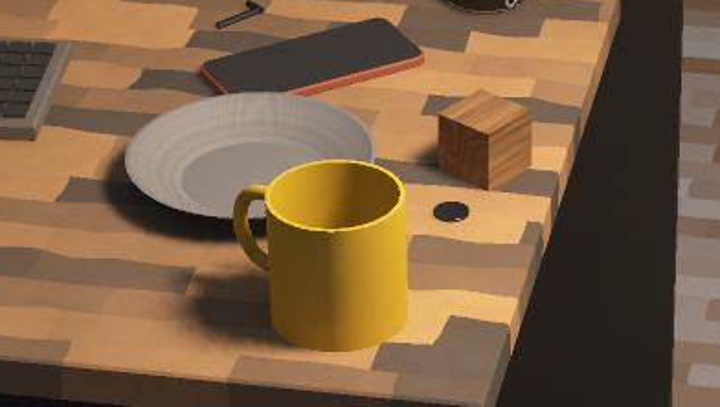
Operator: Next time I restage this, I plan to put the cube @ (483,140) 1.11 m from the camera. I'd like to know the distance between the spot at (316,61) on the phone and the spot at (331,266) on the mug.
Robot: 0.39 m
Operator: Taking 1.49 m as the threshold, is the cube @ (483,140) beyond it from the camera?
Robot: yes
